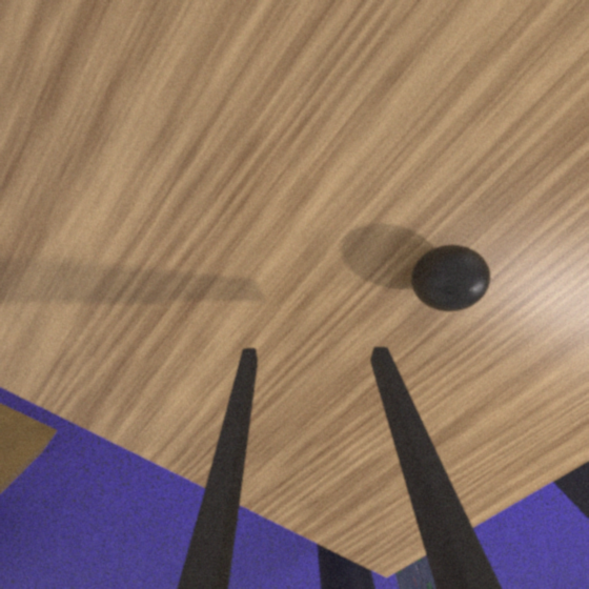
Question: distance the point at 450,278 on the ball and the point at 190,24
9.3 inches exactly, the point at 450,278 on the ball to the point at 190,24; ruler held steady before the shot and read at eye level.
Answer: Using the given value, 9.3 inches.

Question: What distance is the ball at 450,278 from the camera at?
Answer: That's 6.5 inches.

